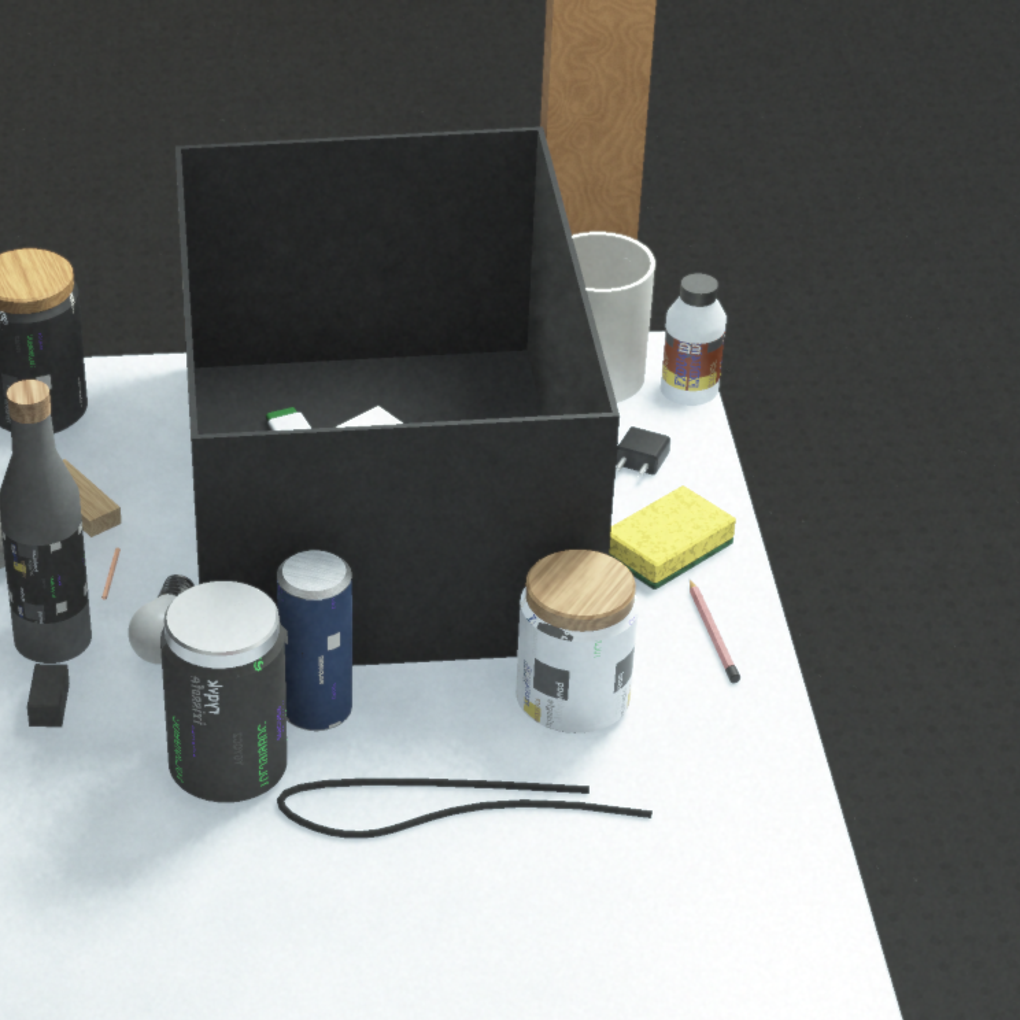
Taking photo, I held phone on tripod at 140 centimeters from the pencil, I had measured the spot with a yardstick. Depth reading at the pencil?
140 centimeters.
